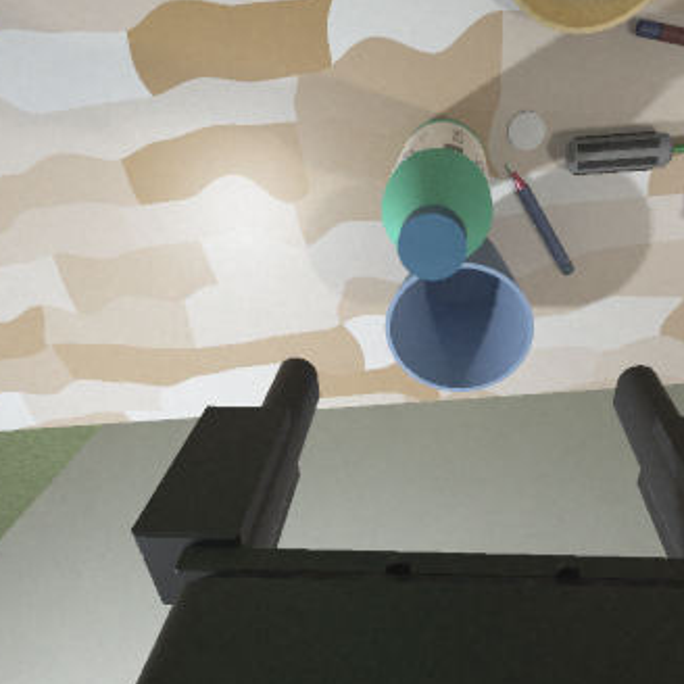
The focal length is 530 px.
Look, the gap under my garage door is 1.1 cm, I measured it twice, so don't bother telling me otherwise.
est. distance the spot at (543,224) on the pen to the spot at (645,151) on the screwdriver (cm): 7.8
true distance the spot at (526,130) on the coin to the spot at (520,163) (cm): 2.2
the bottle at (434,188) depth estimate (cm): 23.6
